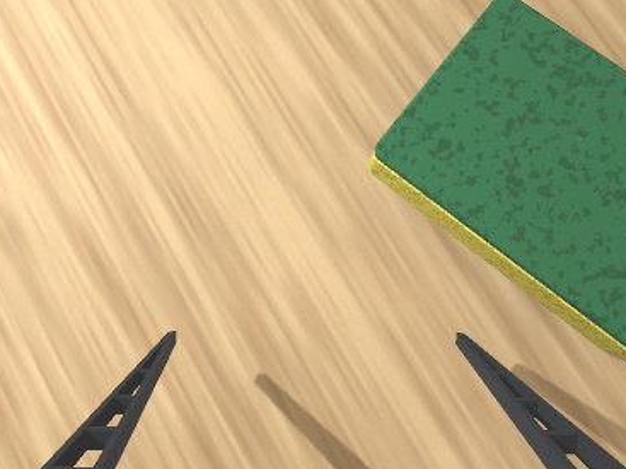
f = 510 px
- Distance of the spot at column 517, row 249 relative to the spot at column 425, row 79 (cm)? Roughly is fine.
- approx. 8 cm
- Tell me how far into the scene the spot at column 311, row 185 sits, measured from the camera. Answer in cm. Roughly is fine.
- approx. 21 cm
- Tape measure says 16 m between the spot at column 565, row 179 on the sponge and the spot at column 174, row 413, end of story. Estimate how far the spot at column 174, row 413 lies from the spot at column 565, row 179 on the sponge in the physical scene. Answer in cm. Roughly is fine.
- Roughly 16 cm. The 16 m figure must have the wrong number or unit.
